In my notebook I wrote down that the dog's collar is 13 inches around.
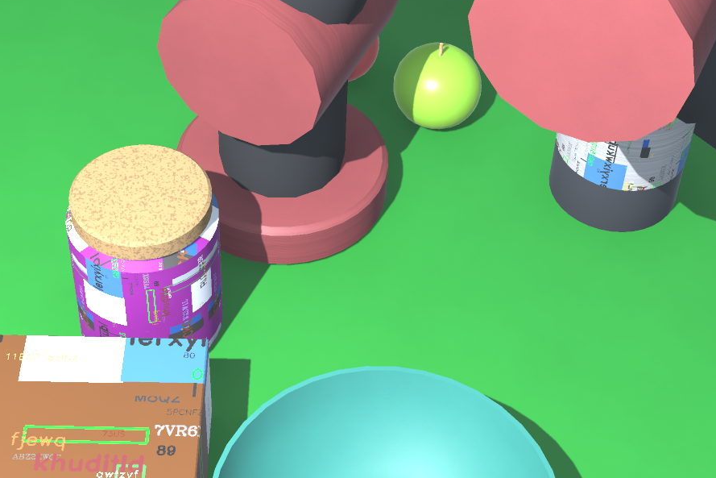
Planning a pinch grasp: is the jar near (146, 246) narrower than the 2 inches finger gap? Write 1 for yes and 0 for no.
0
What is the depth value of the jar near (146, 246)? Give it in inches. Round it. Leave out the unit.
34
